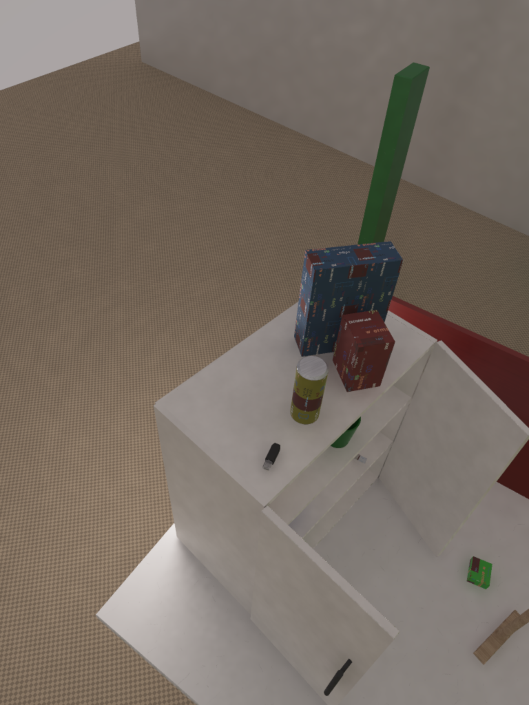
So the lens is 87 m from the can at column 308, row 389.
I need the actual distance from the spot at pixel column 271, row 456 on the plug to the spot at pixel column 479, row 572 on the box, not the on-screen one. Approximately 79.8 cm
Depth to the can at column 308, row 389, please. It looks closer to 86.6 cm, so I'd double-check that 87 m.
